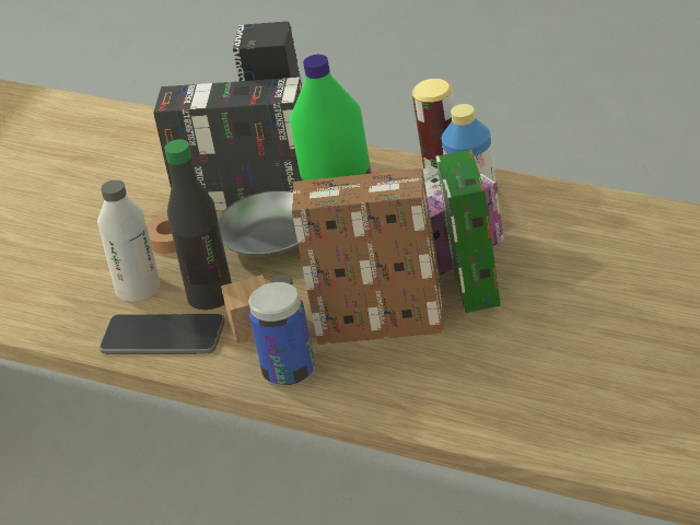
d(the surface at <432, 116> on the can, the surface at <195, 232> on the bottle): 0.37 m
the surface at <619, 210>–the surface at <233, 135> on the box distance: 0.51 m
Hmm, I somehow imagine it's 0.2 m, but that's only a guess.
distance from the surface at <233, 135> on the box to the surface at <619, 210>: 0.51 m
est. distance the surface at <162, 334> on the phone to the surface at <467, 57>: 1.72 m
